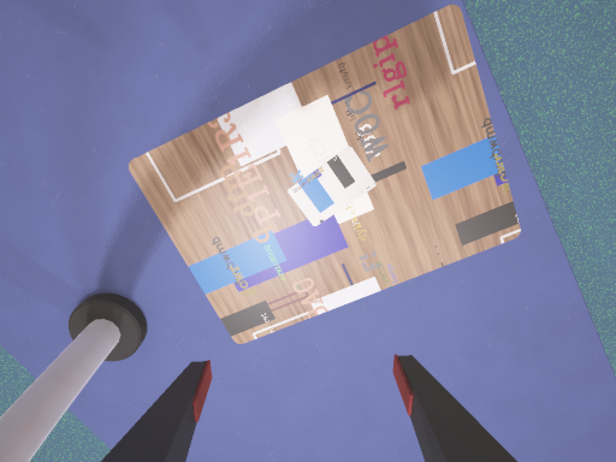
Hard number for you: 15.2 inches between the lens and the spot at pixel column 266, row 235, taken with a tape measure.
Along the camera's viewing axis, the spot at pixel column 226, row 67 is 13.1 inches out.
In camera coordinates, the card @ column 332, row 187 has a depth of 14.5 inches.
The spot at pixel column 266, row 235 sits 15.2 inches from the camera.
